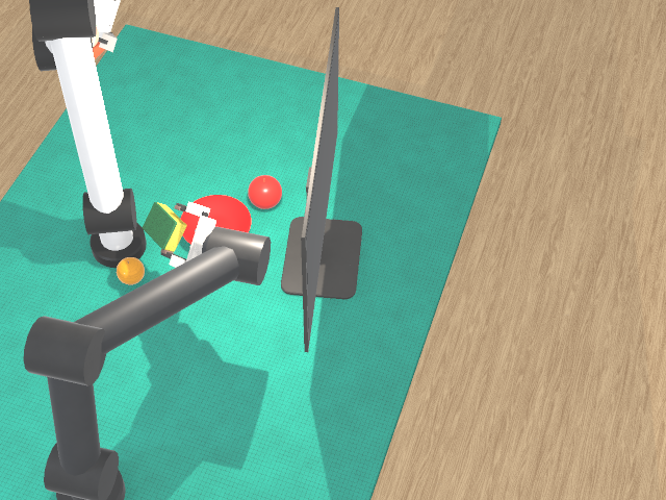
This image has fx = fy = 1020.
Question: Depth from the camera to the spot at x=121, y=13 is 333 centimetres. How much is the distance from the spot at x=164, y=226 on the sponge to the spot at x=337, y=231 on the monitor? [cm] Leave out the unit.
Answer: 36

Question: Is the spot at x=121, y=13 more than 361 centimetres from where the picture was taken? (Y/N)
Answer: N

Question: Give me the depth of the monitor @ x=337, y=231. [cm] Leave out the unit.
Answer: 202

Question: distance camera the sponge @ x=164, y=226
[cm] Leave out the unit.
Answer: 183

